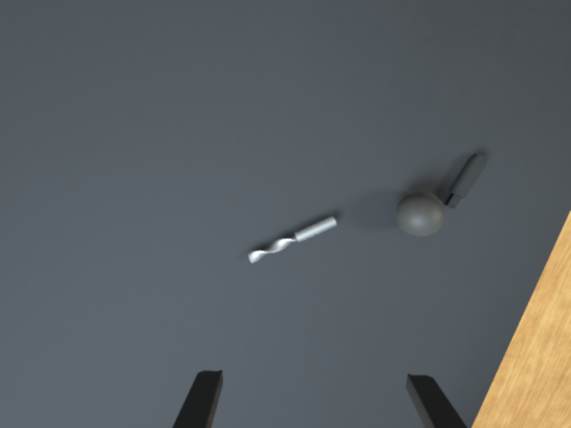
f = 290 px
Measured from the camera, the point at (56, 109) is 24.7 cm away.
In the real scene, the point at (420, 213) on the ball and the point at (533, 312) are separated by 119.9 cm, point to point.
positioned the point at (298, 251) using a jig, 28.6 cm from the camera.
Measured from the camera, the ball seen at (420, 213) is 24 cm away.
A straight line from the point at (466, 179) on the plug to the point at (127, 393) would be 41.5 cm long.
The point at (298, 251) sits 28.6 cm from the camera.
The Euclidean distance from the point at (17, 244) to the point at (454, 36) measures 43.1 cm.
